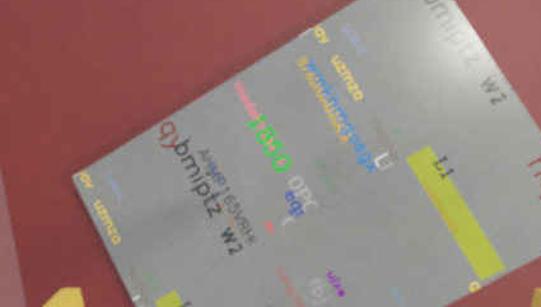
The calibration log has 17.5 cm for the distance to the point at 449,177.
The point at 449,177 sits 17.5 cm from the camera.
